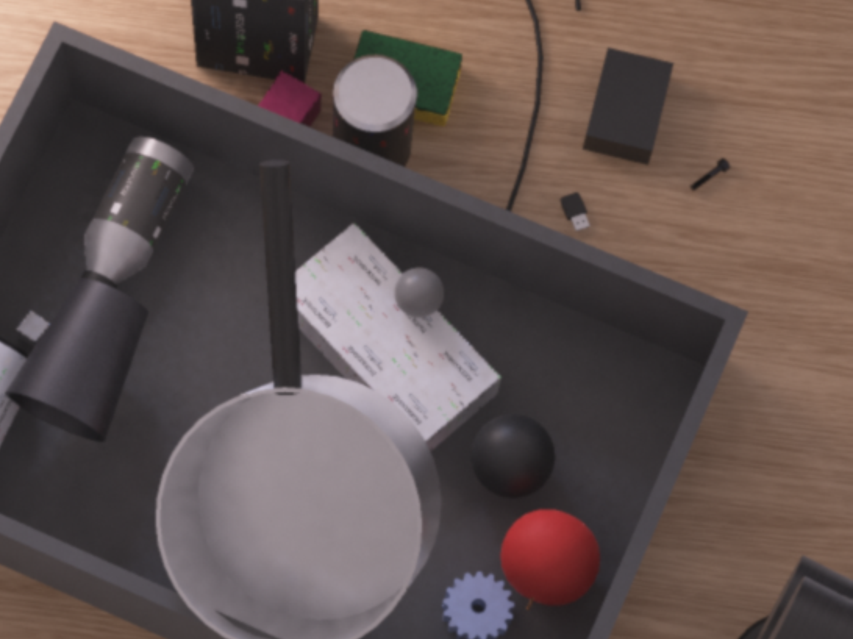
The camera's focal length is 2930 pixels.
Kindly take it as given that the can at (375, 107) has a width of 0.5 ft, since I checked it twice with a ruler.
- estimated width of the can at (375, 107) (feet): 0.5
